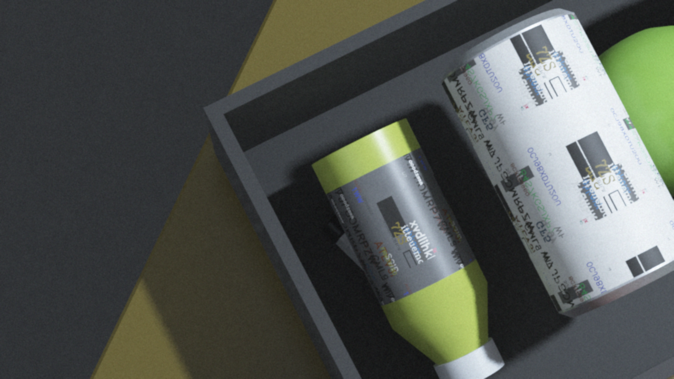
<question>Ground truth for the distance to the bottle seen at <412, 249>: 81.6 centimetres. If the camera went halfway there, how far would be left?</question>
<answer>40.8 centimetres</answer>
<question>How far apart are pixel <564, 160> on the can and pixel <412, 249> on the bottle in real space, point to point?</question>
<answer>10.7 centimetres</answer>
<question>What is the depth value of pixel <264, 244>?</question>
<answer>88.4 centimetres</answer>
